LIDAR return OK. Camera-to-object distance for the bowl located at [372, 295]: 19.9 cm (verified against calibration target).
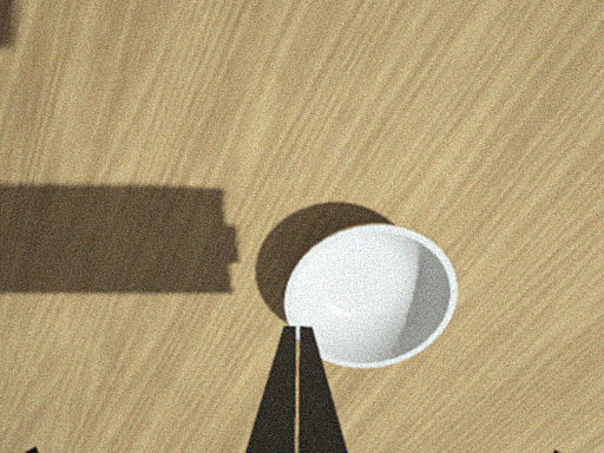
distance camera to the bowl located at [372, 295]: 19.9 cm.
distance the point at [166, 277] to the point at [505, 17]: 19.1 cm.
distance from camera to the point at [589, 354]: 22.4 cm.
